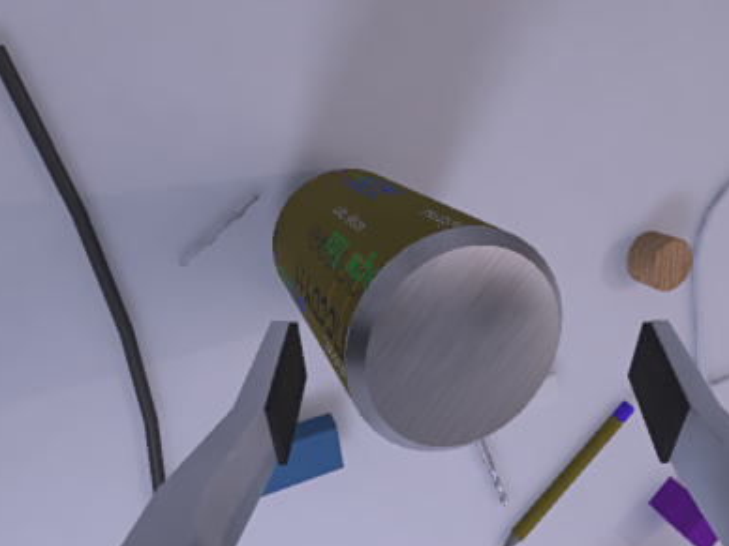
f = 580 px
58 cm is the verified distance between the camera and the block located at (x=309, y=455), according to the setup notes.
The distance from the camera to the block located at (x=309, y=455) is 58 cm.
